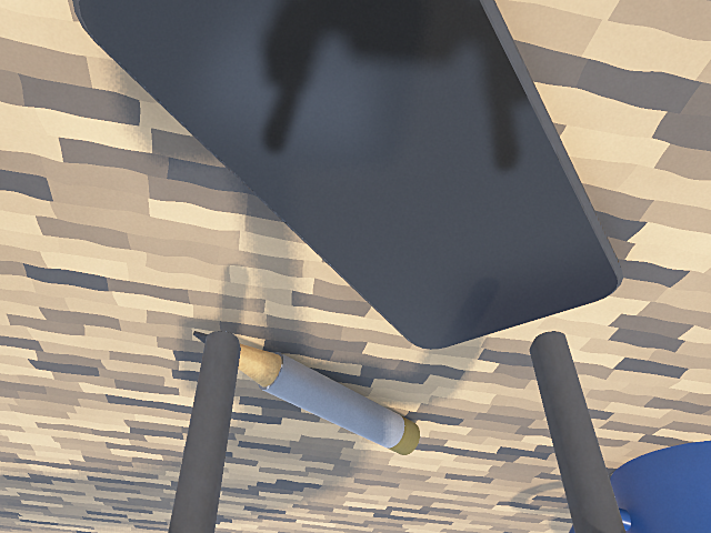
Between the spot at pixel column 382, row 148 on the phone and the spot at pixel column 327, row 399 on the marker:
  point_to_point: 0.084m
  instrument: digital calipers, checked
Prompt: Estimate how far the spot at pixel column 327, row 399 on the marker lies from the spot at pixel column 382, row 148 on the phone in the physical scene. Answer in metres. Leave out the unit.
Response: 0.084

